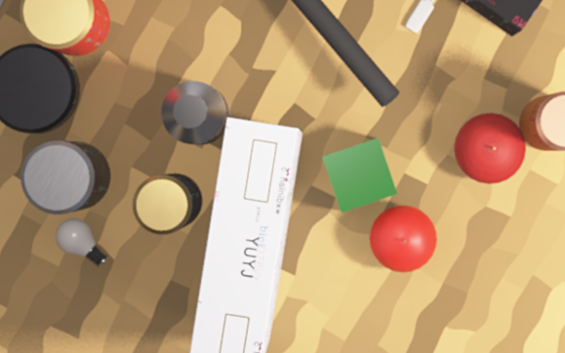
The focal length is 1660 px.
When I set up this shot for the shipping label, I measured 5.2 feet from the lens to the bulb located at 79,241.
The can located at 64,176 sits 4.9 feet from the camera.
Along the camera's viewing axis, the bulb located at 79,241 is 5.2 feet out.
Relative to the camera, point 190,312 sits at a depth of 5.3 feet.
